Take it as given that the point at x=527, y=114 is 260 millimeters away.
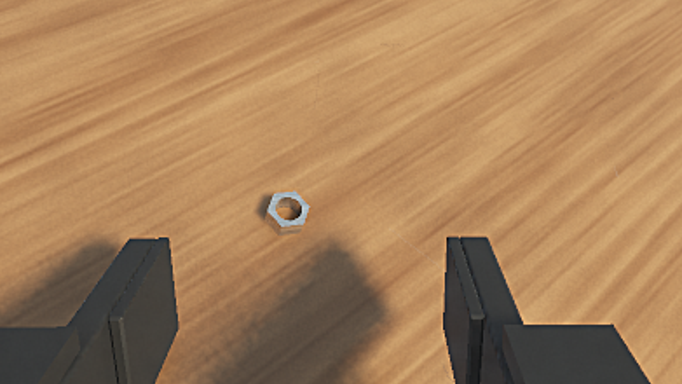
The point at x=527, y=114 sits 260 millimeters from the camera.
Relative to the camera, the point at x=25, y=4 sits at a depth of 231 millimeters.
